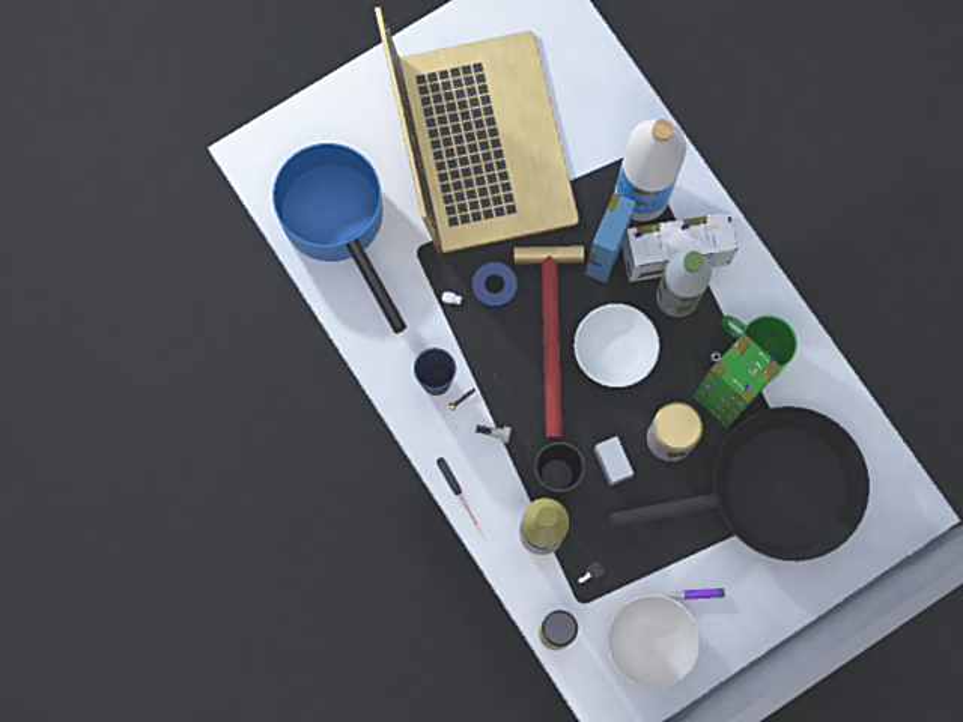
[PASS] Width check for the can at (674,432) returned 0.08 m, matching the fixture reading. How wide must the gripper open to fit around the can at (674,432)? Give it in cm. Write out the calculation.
True span = 8.0 cm (given)
So the width is 8.0 cm.
